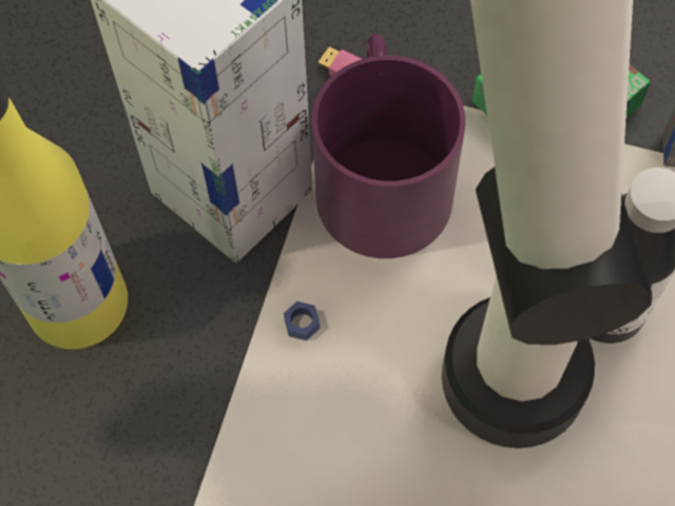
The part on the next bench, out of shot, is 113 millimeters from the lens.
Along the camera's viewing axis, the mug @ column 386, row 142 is 749 millimeters out.
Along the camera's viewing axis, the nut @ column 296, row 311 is 696 millimeters out.
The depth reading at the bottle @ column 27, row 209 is 559 millimeters.
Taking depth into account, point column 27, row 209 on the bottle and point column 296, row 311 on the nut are 191 millimeters apart.
